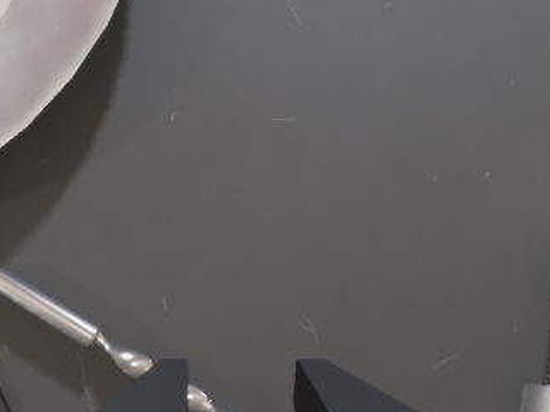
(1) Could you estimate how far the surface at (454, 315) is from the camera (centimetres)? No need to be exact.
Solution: 17
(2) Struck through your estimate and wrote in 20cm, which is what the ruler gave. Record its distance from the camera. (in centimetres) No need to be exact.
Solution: 20
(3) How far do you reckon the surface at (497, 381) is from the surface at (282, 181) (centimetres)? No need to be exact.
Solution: 11
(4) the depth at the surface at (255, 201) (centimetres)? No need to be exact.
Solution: 21
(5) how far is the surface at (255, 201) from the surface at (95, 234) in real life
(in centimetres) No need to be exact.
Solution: 7
